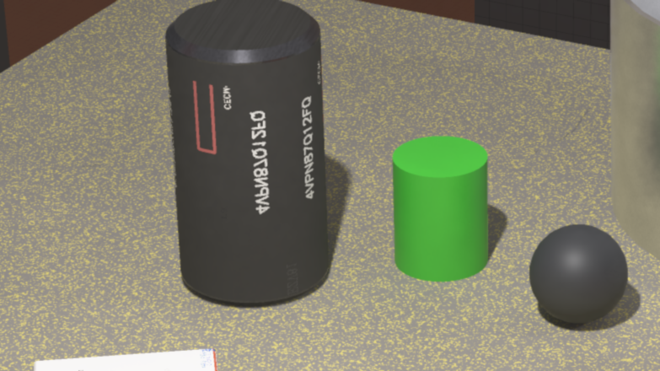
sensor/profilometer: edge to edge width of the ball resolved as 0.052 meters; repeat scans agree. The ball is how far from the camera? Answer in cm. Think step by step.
Actual span: about 5.2 cm (your figure)
Opposite edges: (529, 274), (627, 274)
Span in pixels = 627 - 529 = 98 px
Focal length: about 2640 px
Depth = focal length * actual span / span in pixels = 2640 * 5.2 / 98 = 140.1 cm
